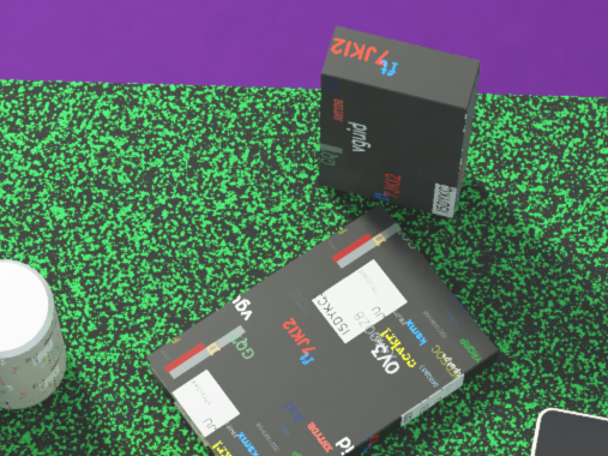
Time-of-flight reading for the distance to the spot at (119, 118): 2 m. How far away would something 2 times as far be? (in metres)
4 m.
